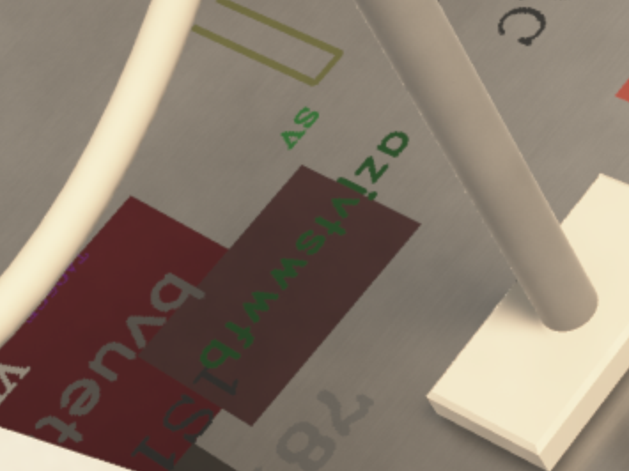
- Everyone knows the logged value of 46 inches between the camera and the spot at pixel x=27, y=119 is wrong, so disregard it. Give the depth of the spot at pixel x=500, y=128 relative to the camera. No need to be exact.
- 28 inches
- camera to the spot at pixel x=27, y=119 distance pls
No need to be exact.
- 39 inches
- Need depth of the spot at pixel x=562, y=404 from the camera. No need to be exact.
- 30 inches
